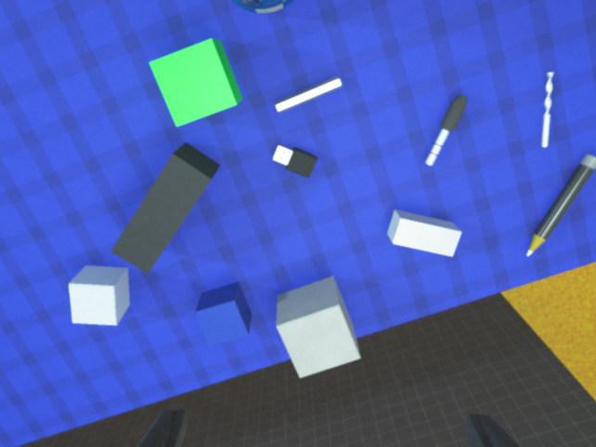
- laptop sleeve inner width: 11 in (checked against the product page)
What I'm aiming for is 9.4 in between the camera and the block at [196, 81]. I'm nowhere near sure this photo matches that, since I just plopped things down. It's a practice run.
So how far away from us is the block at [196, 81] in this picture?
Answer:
12.6 in
